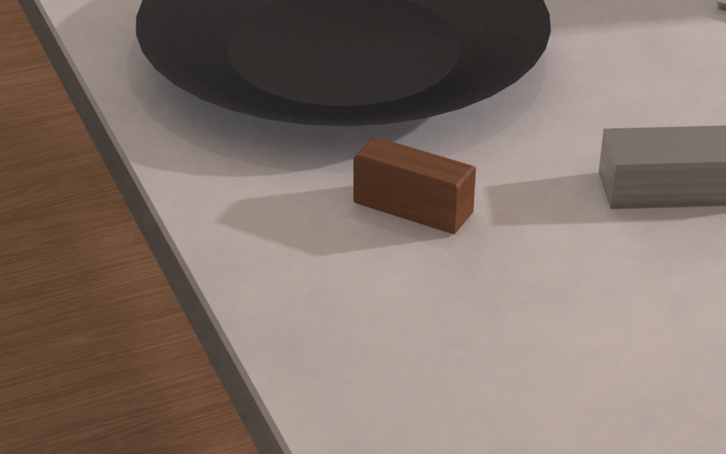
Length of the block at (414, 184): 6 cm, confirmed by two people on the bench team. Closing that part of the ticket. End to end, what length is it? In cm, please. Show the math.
Real size ≈ 6.0 cm (from the question)
No estimate is needed, so the answer is 6.0 cm.
